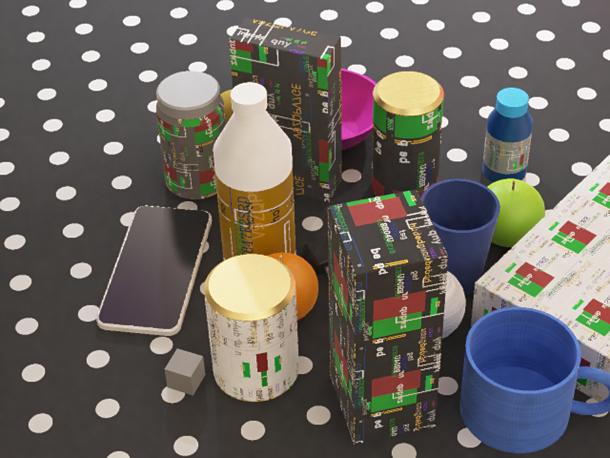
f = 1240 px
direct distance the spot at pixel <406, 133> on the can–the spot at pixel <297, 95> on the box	107 mm.
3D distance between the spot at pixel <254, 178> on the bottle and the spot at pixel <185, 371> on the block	173 mm.
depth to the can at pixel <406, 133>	1154 mm.
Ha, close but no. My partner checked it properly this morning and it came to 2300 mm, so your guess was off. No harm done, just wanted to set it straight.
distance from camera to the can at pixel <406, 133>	2300 mm.
